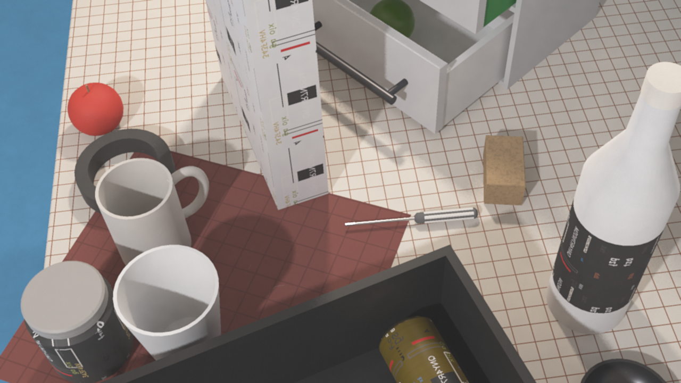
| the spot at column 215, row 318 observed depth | 74 cm |
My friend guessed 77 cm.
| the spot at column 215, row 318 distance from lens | 74 cm |
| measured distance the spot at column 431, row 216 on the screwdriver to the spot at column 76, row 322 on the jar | 36 cm |
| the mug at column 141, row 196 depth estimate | 86 cm |
